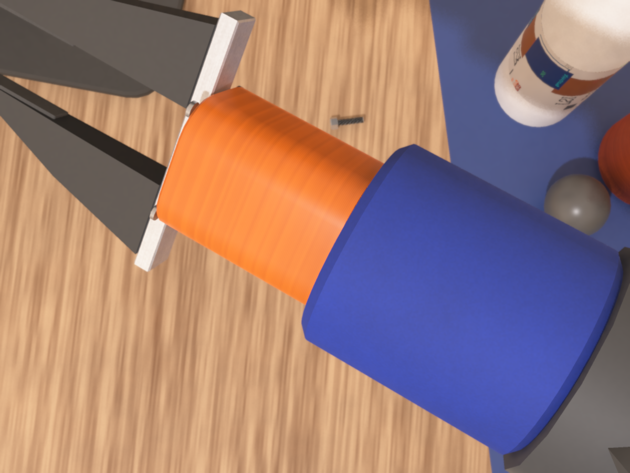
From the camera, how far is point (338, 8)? about 569 mm
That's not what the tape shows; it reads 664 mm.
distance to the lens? 664 mm
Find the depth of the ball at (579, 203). about 593 mm
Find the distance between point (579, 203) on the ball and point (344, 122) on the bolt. about 195 mm
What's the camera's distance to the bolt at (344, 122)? about 645 mm
